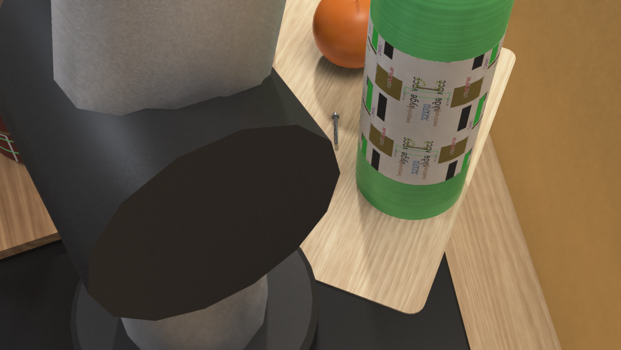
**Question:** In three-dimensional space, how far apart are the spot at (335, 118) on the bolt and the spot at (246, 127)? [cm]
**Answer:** 31.8 cm

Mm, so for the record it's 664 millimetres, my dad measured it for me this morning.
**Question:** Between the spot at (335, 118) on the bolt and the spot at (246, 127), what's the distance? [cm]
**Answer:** 66.4 cm

